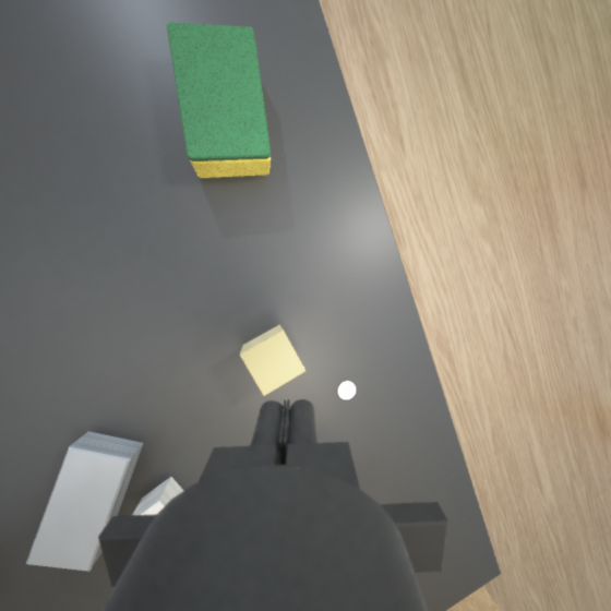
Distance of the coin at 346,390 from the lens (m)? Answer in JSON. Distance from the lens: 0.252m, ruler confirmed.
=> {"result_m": 0.252}
